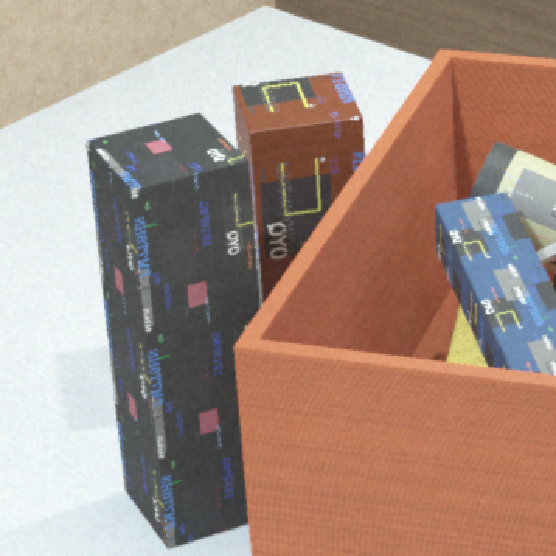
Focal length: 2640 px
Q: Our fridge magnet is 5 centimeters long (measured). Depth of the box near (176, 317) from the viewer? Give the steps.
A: True size ≈ 25.3 cm
Opposite edges: (163, 122), (209, 535)
Size in the image = √((209 − 163)² + (535 − 122)²) = 416 px
Distance = focal length × true size ÷ size in the image = 2640 × 25.3 ÷ 416 = 160.6 cm
